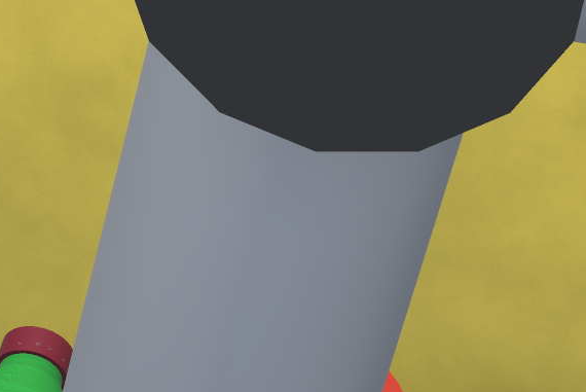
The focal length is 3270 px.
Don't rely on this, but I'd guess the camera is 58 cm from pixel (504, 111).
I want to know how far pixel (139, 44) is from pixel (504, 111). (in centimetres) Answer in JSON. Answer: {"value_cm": 72.7}
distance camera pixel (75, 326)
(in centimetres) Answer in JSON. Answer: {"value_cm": 157.5}
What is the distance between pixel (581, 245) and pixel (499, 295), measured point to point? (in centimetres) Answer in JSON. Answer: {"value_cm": 5}
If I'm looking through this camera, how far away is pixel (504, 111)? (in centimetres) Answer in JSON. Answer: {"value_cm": 76.8}
